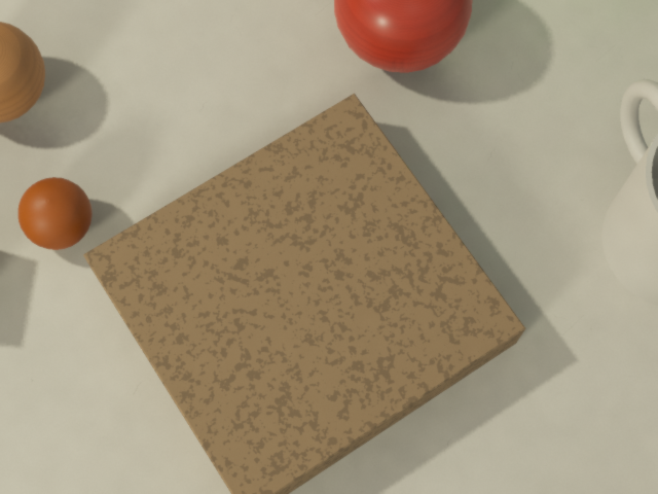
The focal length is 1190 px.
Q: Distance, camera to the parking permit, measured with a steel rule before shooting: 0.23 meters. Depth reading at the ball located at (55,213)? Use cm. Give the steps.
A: Actual size ≈ 3.9 cm
Edge pixels: (29, 187), (80, 239)
Apparent size = √((80 - 29)² + (239 - 187)²) = 73 px
Depth = focal length × actual size / apparent size = 1190 × 3.9 / 73 = 63.6 cm
